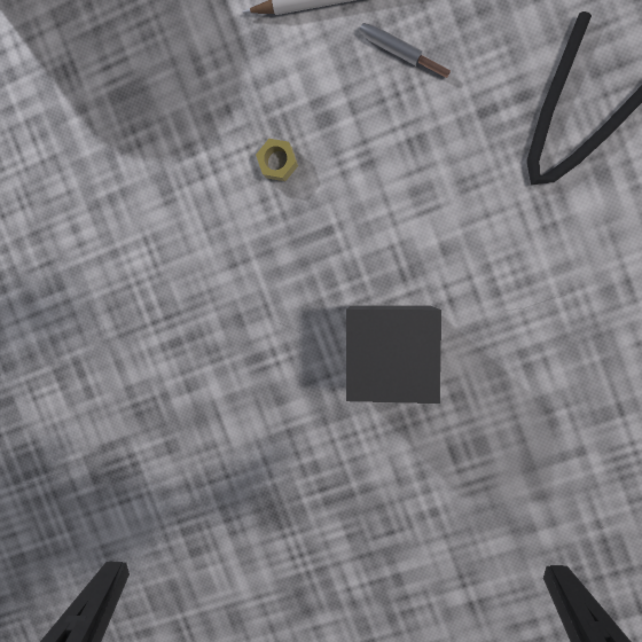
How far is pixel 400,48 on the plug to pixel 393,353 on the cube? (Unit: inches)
6.3
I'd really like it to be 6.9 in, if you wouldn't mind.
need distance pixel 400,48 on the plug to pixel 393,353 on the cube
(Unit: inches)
6.3
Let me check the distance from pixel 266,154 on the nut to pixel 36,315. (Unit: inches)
6.7
